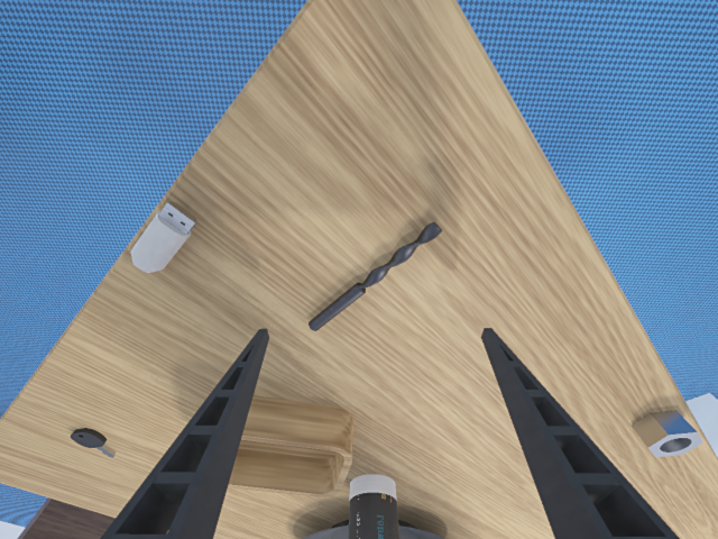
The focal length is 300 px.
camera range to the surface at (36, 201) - 107.2 centimeters
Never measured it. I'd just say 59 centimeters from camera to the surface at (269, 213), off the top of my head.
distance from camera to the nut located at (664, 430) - 21.6 centimeters
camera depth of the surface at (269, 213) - 14.5 centimeters
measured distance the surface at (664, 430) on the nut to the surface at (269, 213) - 31.1 centimeters
